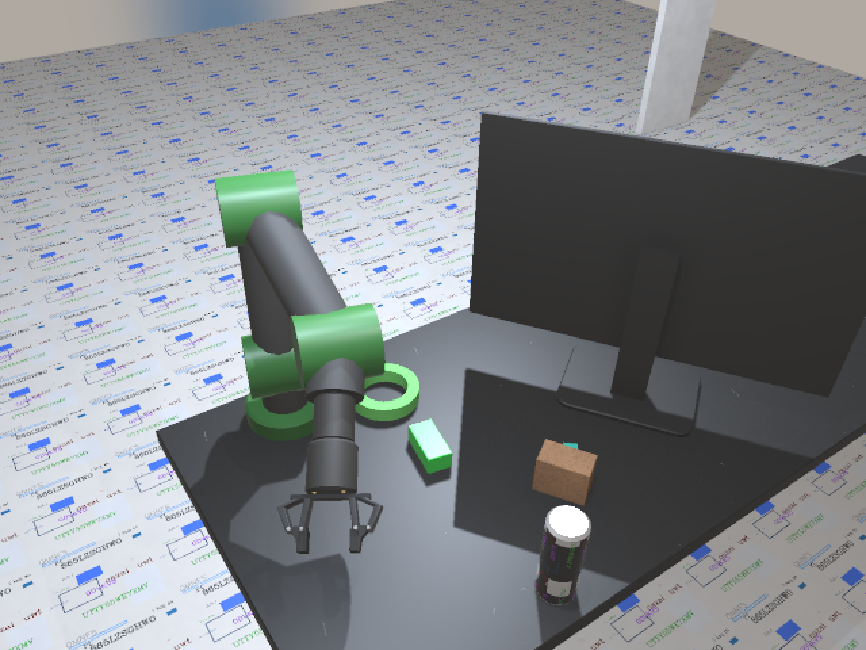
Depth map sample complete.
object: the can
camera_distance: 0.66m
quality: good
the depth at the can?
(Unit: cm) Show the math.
Depth = 66.0 cm (as stated)
Answer: 66.0 cm
